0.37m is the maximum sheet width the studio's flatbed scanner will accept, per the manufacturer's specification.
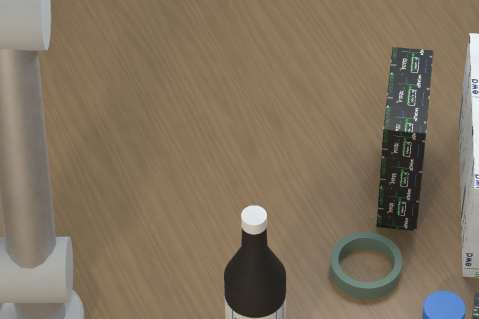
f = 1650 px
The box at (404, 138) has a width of 0.05m.
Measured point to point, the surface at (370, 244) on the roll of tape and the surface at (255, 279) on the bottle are 0.33m apart.
